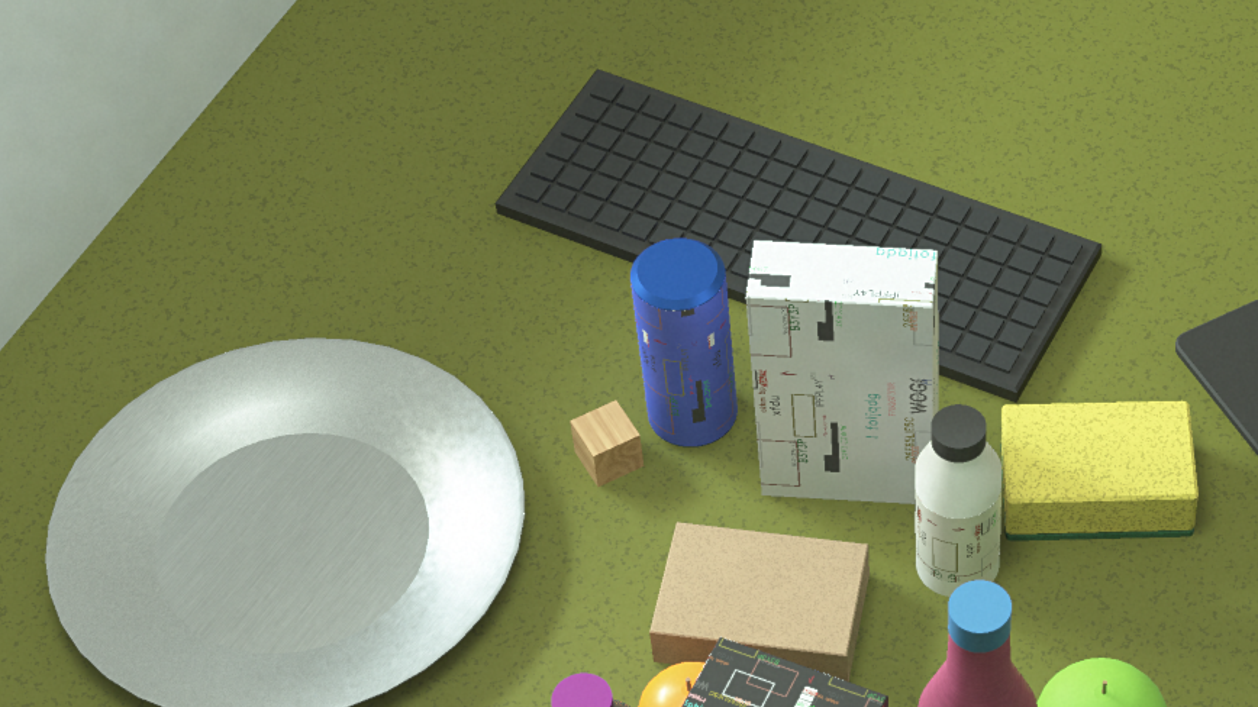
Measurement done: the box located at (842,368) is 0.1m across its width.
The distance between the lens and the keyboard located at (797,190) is 1.8m.
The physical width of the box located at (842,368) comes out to 0.1m.
